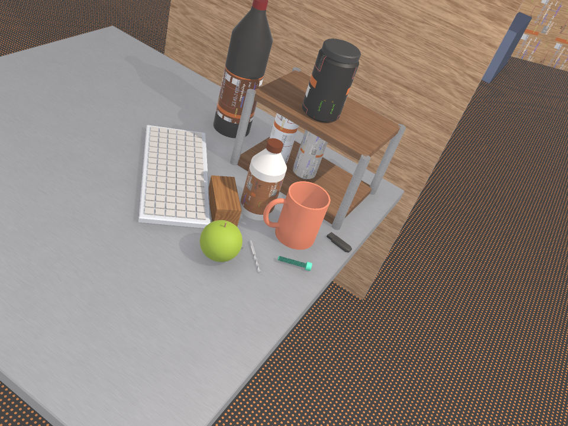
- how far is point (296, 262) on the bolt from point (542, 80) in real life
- 3620mm
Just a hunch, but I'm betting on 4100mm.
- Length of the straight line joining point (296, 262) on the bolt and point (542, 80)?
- 3620mm
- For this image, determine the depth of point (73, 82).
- 1287mm
